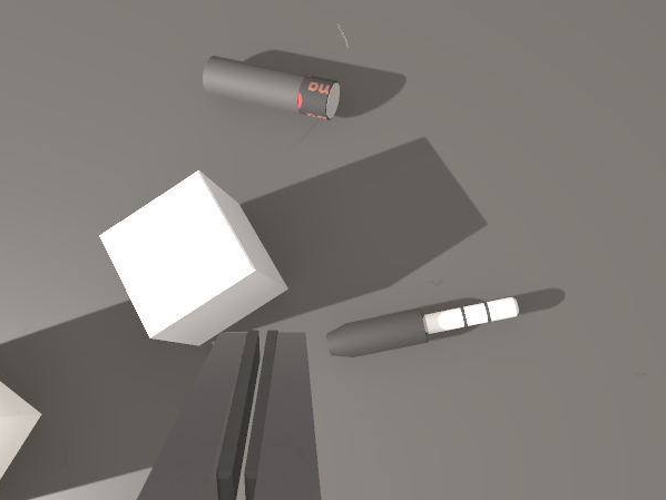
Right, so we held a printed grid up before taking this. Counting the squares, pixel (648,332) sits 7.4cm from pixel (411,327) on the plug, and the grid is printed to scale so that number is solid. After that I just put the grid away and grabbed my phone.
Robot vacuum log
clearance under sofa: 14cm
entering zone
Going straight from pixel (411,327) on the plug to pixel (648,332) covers 7.4cm.
